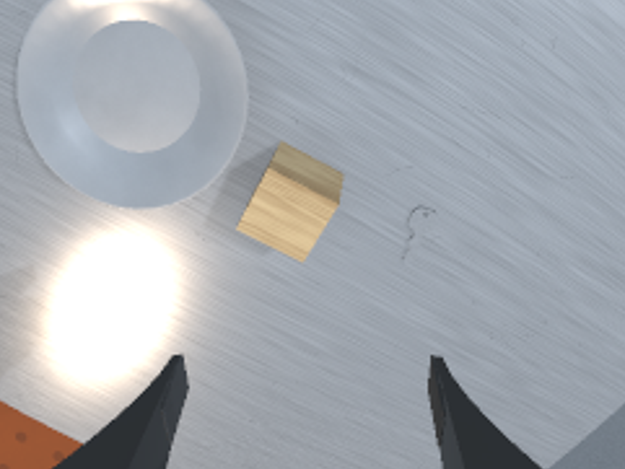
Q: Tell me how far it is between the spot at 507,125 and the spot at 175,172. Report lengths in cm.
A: Approximately 23.2cm
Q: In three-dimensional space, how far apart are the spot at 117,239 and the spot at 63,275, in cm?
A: Approximately 7.1cm
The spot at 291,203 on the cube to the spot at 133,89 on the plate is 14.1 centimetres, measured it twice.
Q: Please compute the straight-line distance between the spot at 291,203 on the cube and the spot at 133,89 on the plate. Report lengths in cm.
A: 14.1cm
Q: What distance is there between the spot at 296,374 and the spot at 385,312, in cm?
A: Approximately 10.2cm
